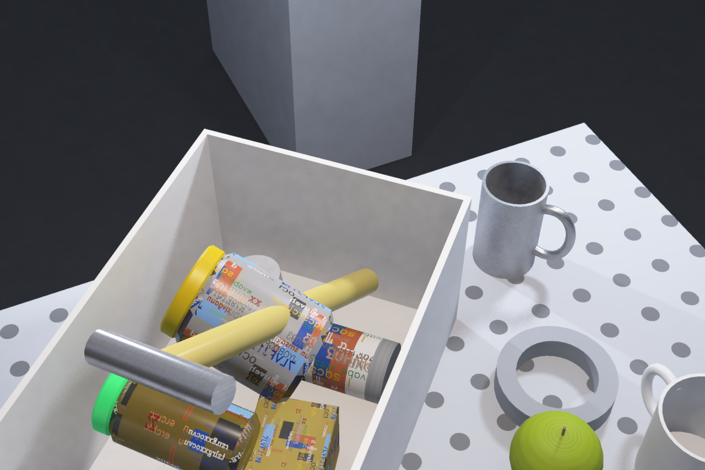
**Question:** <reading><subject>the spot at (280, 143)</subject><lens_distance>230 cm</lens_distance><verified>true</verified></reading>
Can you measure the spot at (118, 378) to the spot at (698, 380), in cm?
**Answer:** Straight line: 46.8 cm.

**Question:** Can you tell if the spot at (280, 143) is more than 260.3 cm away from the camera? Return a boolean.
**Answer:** false

